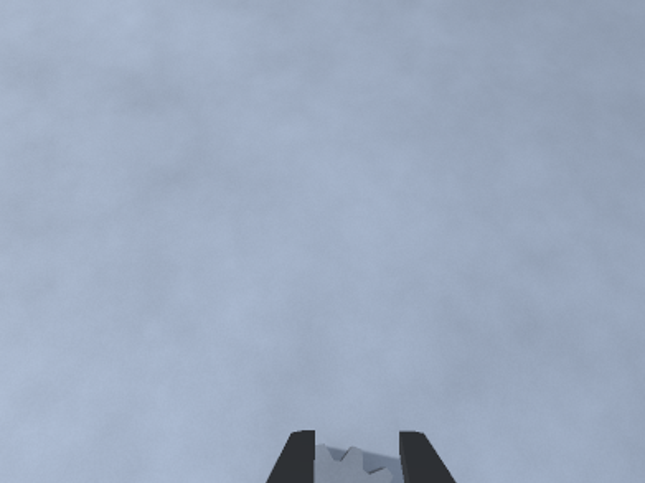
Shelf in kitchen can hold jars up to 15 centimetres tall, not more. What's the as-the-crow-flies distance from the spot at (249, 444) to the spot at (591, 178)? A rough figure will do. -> A straight line from the spot at (249, 444) to the spot at (591, 178) would be 20 centimetres long.
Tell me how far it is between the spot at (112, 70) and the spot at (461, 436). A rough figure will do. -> Measured in 3D, the distance from the spot at (112, 70) to the spot at (461, 436) is 24 centimetres.
